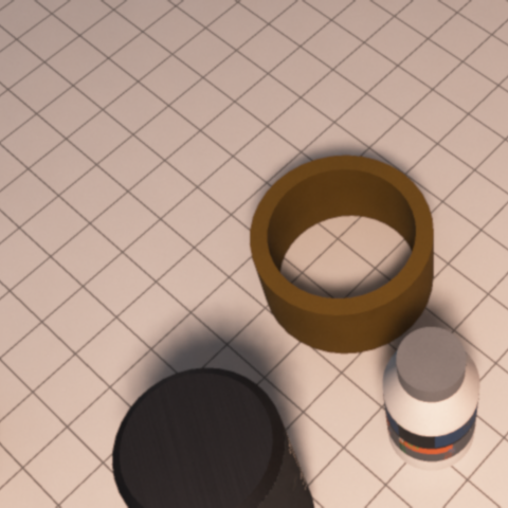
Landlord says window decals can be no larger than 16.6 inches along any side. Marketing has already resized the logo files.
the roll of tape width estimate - 3.6 inches
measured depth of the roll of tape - 21.4 inches
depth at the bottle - 16.6 inches
